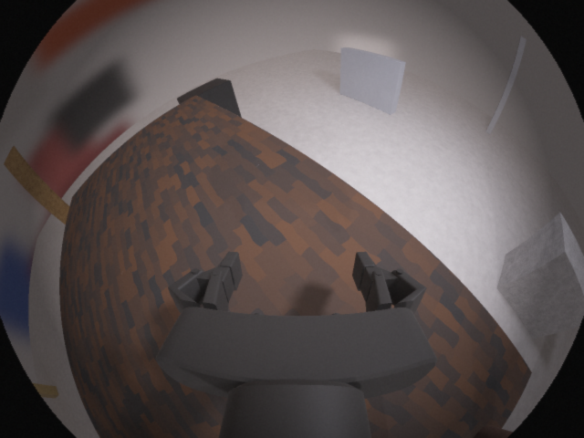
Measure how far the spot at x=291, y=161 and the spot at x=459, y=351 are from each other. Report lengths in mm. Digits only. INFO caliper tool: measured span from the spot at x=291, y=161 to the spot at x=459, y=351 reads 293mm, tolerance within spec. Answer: 293
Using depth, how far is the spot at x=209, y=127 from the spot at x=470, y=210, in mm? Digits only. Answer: 1554
